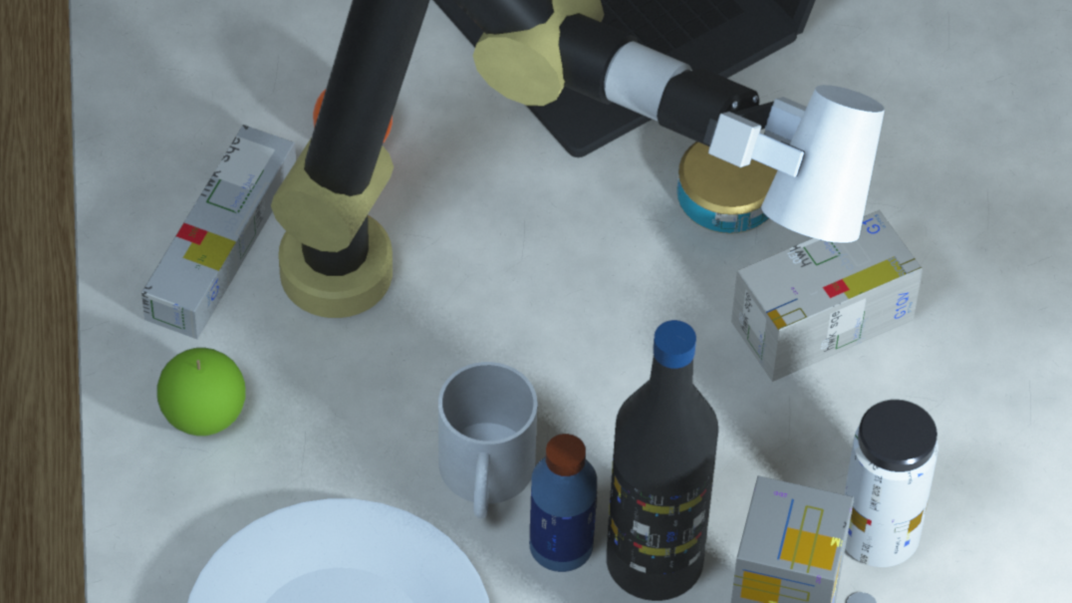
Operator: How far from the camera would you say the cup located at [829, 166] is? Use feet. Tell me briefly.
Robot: About 8.1 feet.
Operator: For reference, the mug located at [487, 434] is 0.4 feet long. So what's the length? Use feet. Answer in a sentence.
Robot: It's 0.4 feet, as stated.
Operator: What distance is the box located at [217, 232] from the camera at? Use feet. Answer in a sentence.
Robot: That's 10.1 feet.
